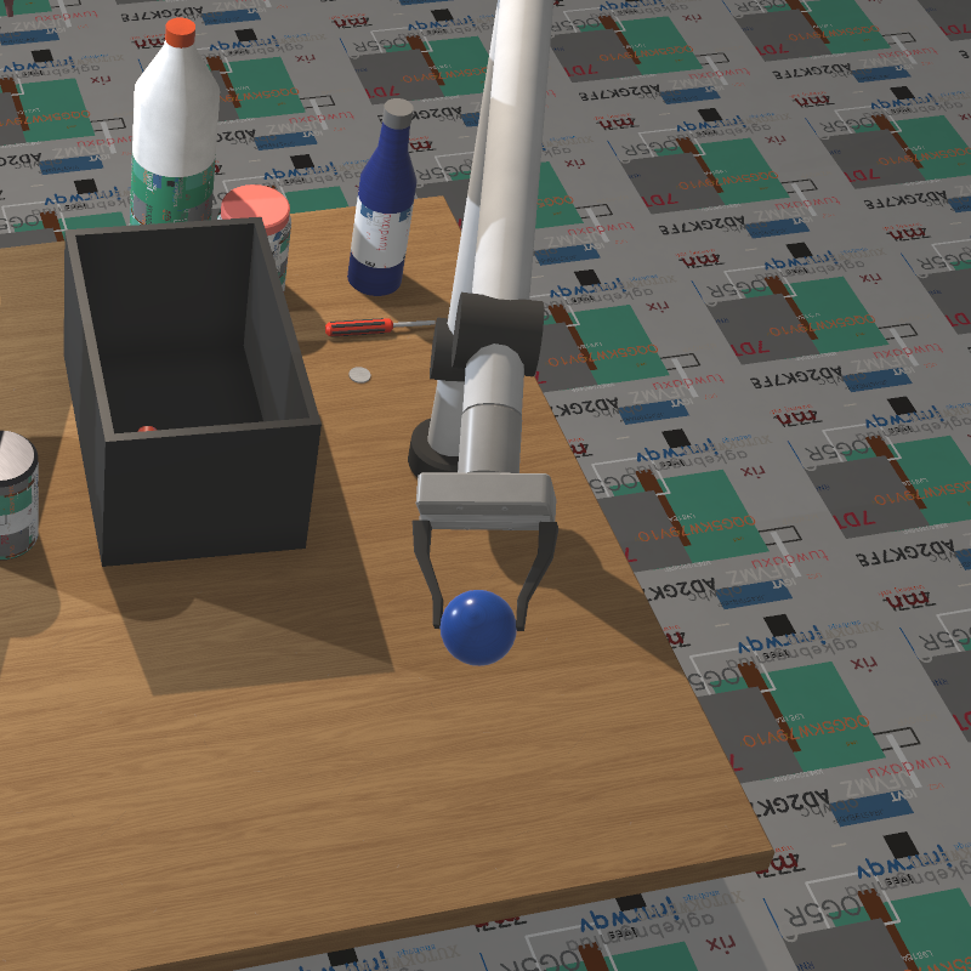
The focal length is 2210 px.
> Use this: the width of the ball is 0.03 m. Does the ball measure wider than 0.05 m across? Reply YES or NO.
NO
